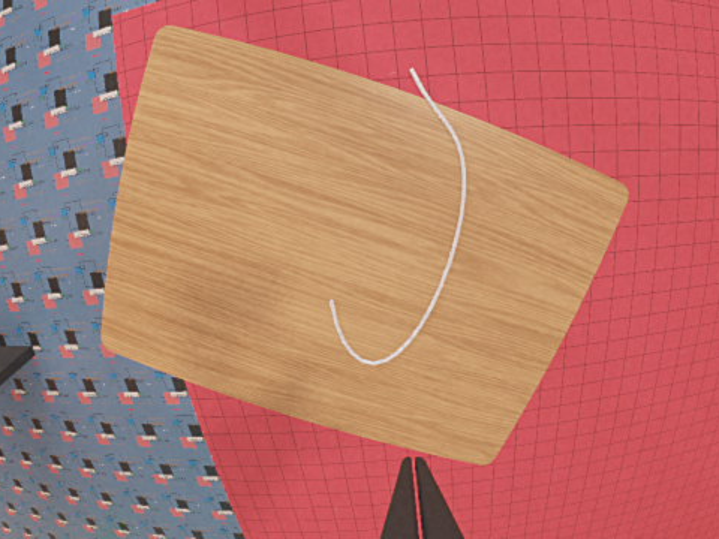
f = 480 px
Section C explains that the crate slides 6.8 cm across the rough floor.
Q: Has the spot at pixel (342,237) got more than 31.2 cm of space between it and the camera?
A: Yes.
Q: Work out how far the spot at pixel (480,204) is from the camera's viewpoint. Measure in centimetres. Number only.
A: 38.8
